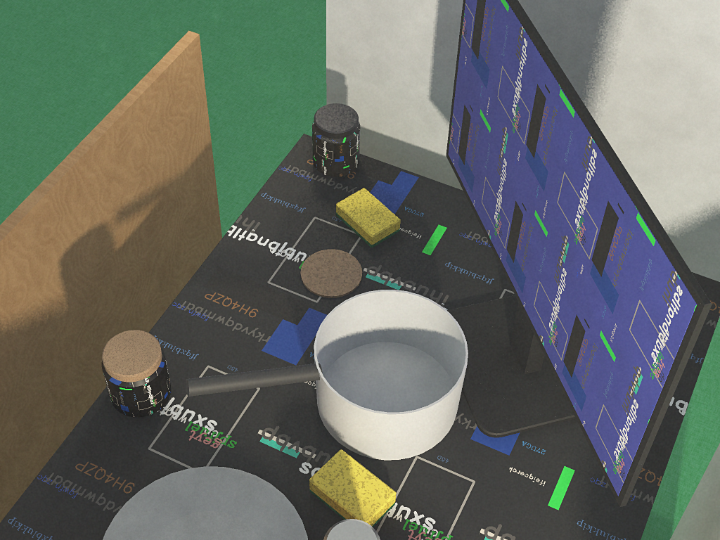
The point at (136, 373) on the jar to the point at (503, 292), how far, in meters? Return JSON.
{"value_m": 0.56}
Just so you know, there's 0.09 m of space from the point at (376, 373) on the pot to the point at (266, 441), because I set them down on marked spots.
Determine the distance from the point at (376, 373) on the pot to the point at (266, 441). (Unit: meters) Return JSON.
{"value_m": 0.09}
